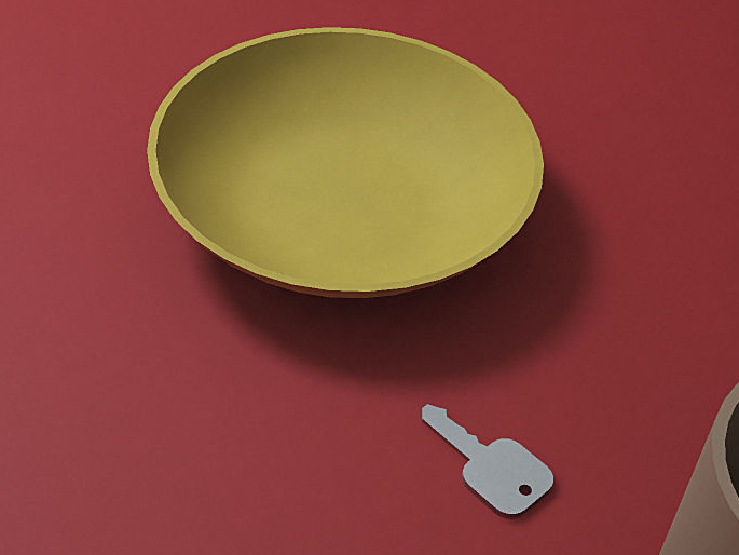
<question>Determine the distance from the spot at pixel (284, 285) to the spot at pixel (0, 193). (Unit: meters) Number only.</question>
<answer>0.126</answer>
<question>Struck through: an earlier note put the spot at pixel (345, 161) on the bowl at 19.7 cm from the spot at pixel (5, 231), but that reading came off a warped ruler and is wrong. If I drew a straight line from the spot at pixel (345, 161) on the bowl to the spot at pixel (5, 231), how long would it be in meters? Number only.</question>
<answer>0.127</answer>
